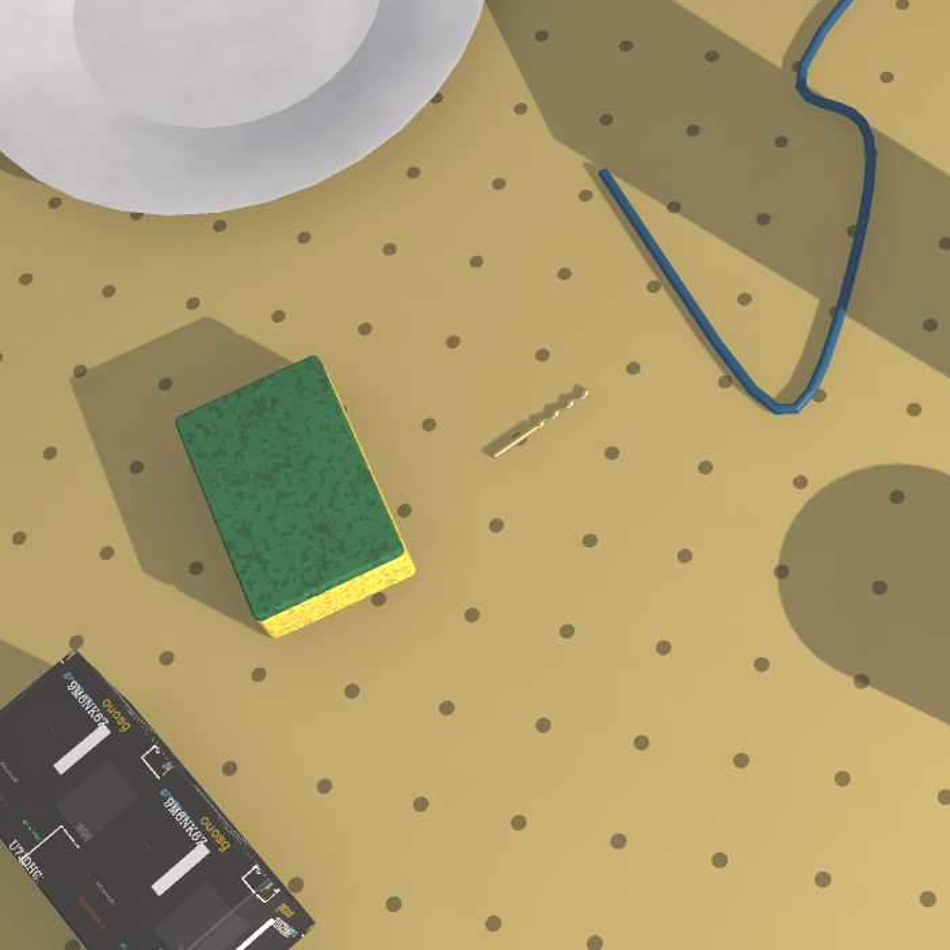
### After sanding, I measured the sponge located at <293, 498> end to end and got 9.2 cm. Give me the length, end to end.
9.2 cm.

